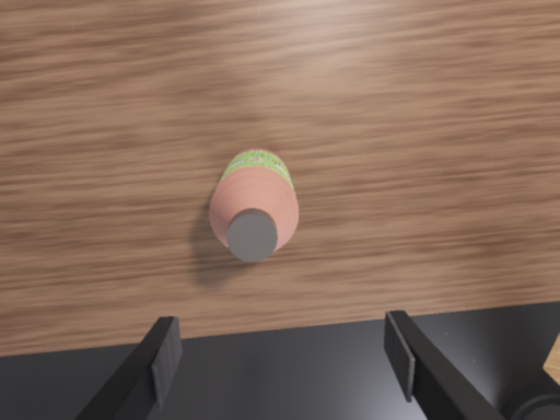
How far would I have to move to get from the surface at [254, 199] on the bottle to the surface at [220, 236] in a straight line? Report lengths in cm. roughly 4.3 cm
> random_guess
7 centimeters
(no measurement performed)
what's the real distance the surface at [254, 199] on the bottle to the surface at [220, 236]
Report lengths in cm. roughly 4.3 cm
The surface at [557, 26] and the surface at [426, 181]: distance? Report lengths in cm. roughly 17.5 cm
